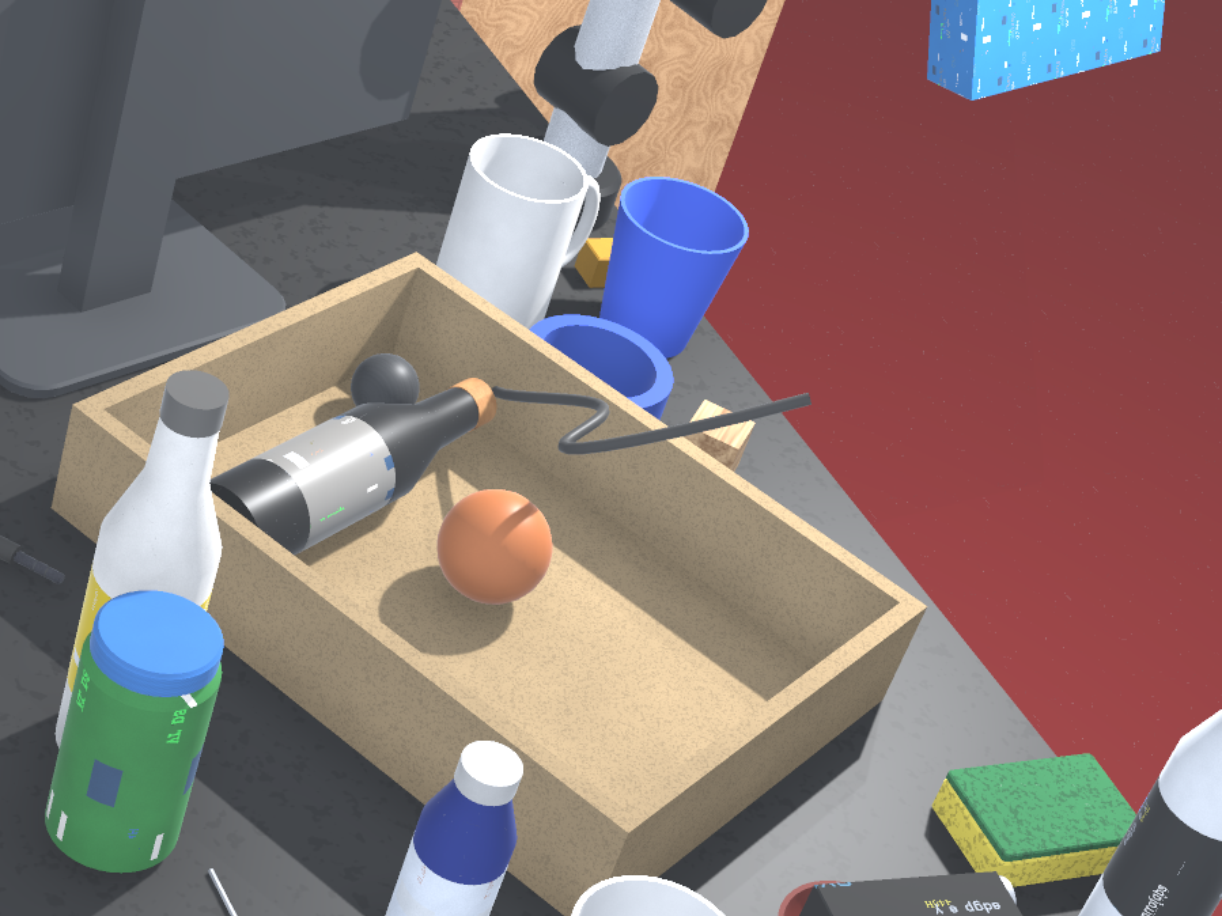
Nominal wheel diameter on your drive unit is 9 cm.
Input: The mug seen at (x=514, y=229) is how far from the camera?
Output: Around 171 cm
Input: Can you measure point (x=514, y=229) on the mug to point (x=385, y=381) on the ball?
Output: Around 15 cm
